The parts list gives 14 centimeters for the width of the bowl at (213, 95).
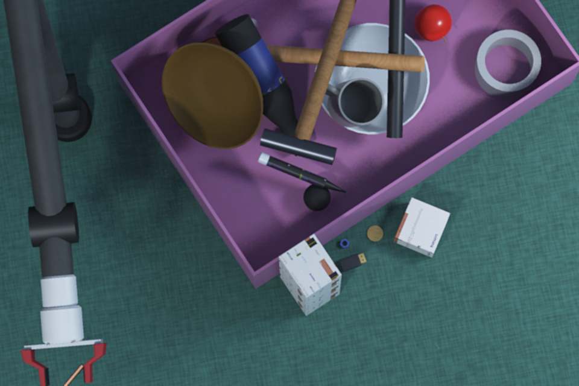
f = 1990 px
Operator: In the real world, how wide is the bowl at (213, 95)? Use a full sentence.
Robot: The width of the bowl at (213, 95) is 14 centimeters.
